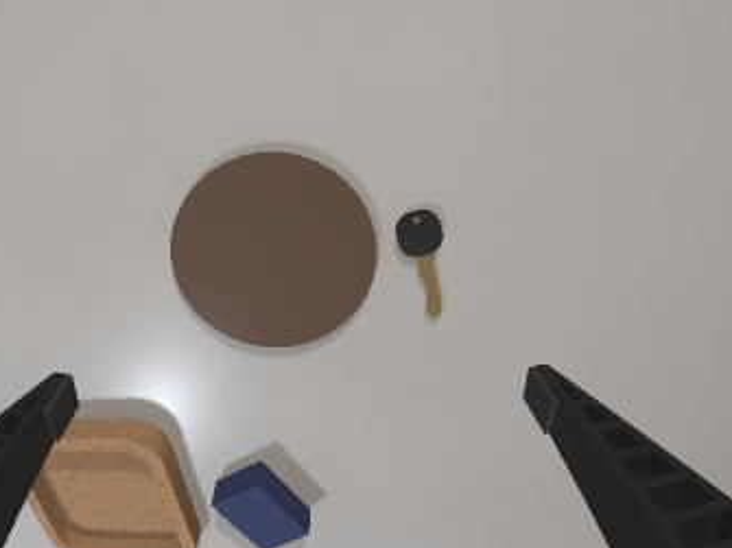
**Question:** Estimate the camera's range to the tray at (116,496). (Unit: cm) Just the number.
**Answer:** 27.6

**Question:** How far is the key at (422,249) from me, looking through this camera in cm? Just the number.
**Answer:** 23.4

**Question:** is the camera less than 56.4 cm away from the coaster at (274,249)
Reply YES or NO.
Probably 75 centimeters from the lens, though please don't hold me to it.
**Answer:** YES

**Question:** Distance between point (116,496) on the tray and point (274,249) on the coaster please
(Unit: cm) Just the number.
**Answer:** 17.6

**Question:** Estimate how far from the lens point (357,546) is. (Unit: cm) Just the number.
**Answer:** 30.7

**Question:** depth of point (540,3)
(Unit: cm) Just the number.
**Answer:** 20.1

